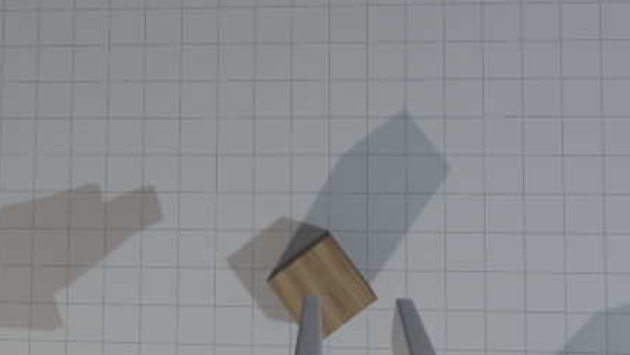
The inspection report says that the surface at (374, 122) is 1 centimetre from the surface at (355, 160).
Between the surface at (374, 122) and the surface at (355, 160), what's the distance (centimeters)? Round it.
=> Measured point to point, the surface at (374, 122) and the surface at (355, 160) are 1 centimetre apart.
